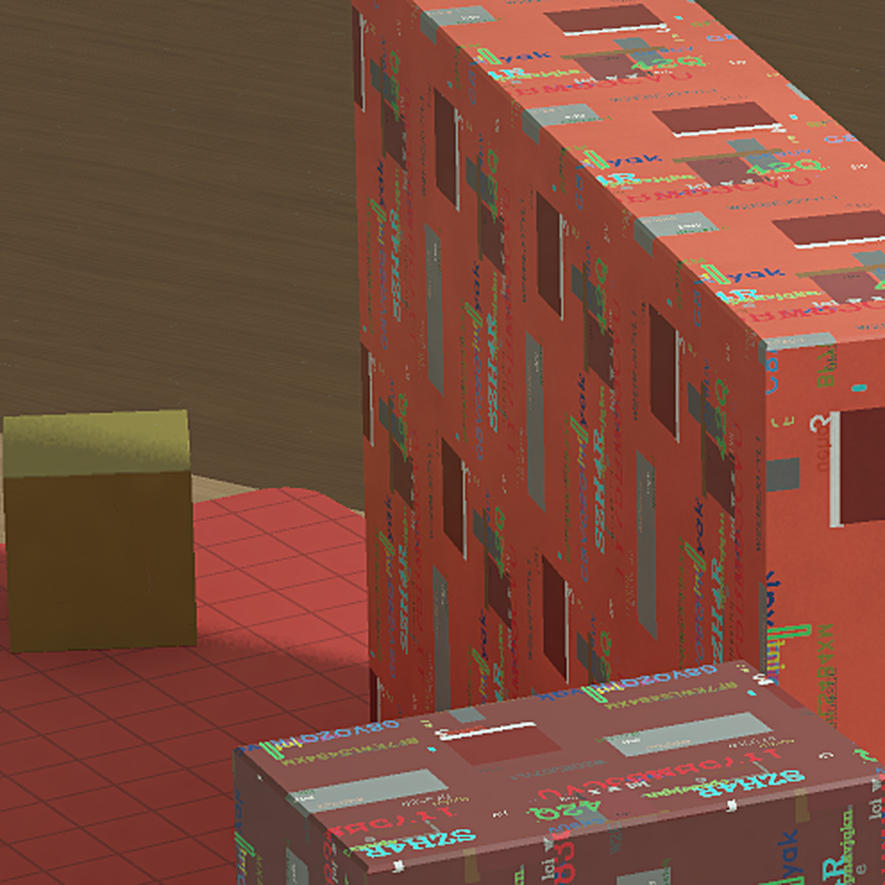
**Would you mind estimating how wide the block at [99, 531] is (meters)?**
0.05 metres wide.

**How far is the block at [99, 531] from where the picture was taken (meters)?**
I'd say 1.67 metres.

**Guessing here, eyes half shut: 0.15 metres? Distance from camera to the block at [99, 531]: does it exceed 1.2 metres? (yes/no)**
yes

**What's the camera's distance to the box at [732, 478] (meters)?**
It's about 1.31 metres away.

